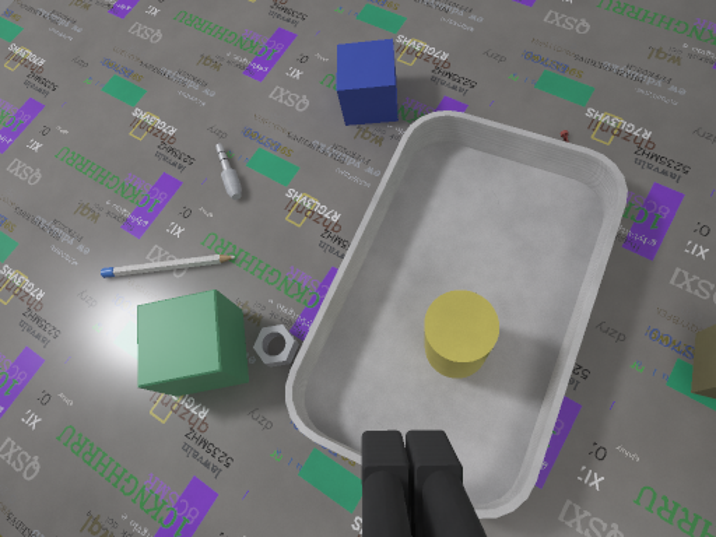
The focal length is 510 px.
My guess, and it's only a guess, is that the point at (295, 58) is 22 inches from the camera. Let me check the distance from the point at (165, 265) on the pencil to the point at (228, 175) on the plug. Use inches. Going straight from the point at (165, 265) on the pencil to the point at (228, 175) on the plug covers 3.4 inches.
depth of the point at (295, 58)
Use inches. In camera coordinates, the point at (295, 58) has a depth of 17.9 inches.
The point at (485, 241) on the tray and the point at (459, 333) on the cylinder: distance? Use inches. Measured point to point, the point at (485, 241) on the tray and the point at (459, 333) on the cylinder are 4.2 inches apart.
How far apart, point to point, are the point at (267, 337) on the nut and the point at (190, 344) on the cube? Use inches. The Euclidean distance from the point at (267, 337) on the nut to the point at (190, 344) on the cube measures 2.3 inches.
